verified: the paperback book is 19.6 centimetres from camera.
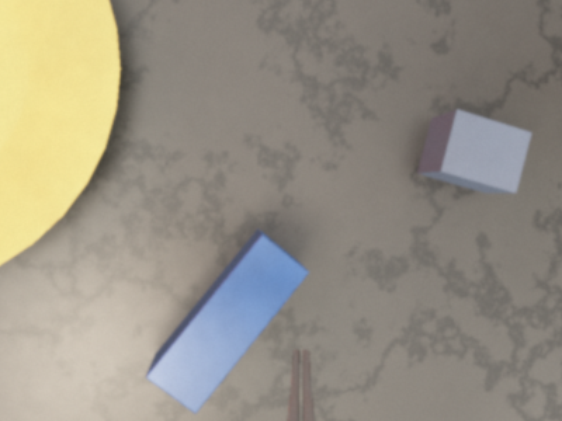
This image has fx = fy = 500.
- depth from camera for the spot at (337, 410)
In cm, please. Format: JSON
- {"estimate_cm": 30.1}
